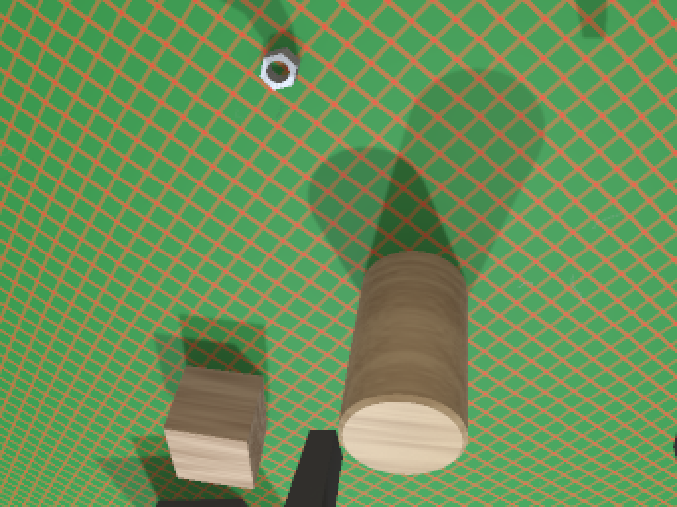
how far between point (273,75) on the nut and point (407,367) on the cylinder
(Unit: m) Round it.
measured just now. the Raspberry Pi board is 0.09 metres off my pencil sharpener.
about 0.09 metres

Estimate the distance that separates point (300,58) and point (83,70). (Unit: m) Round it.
about 0.07 metres

